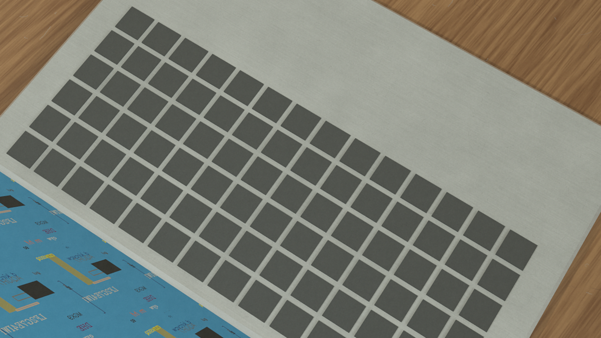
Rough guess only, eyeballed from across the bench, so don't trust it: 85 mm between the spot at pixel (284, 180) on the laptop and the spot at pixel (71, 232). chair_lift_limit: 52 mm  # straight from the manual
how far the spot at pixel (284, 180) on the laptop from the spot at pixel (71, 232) About 113 mm
